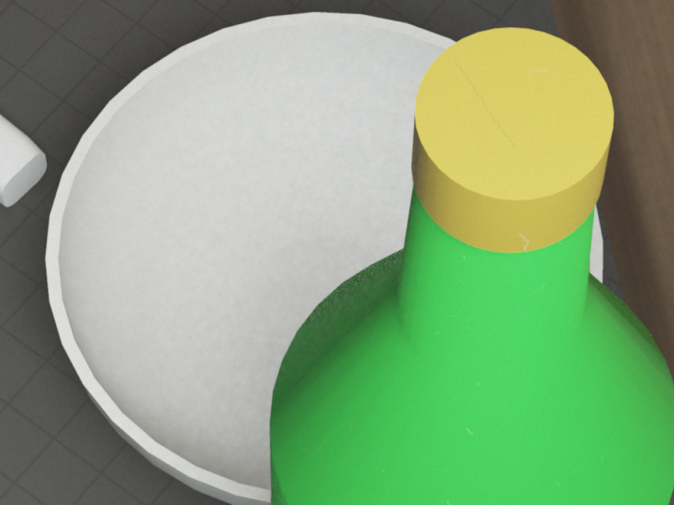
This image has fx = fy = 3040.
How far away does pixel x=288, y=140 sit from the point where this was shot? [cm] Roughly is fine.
78 centimetres
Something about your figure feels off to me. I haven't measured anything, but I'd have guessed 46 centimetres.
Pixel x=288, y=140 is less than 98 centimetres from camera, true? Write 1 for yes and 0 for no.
1
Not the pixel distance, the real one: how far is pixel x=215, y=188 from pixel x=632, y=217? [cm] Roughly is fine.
11 centimetres
